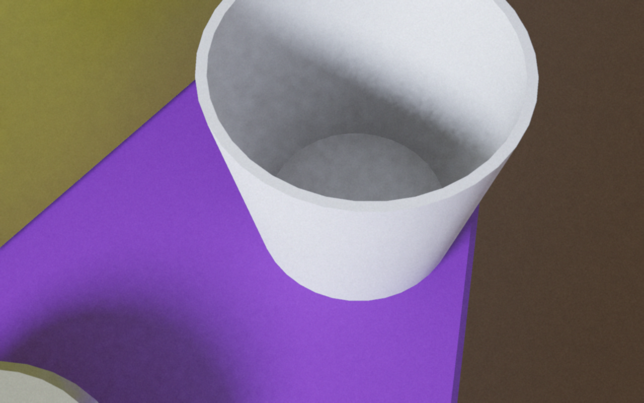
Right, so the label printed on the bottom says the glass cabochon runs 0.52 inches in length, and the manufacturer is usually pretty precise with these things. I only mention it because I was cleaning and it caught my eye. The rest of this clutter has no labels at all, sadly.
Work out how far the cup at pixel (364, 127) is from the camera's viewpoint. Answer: 14.2 inches.
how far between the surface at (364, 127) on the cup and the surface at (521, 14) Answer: 51.2 inches.
